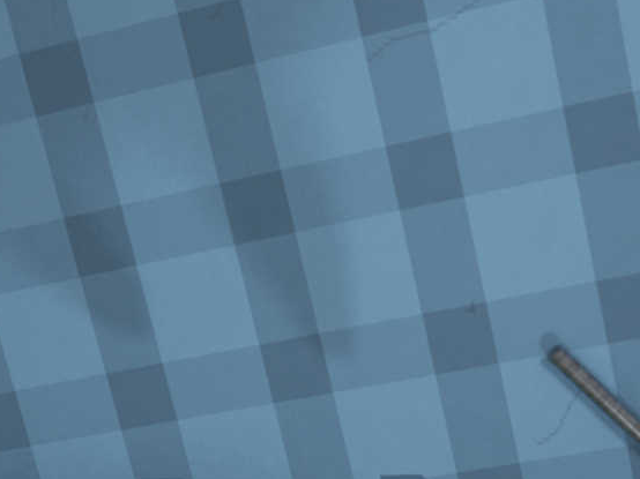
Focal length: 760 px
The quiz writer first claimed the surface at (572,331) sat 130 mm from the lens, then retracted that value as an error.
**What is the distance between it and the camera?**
150 mm.

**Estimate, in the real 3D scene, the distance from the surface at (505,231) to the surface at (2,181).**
105 mm.

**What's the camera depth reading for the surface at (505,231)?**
148 mm.

